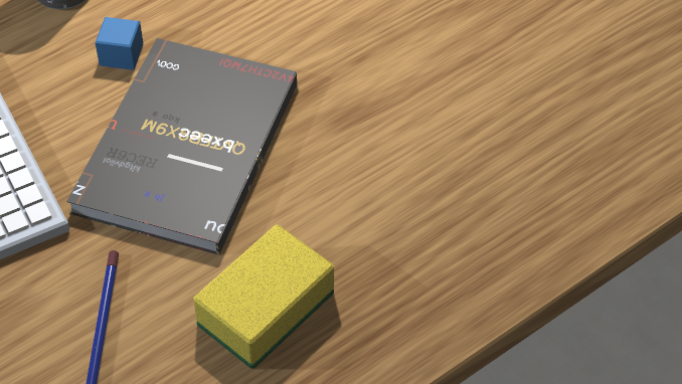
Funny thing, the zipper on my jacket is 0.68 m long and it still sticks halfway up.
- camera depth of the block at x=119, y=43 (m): 1.17
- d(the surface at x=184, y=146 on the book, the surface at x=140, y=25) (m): 0.13
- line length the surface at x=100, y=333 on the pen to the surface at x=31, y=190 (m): 0.14
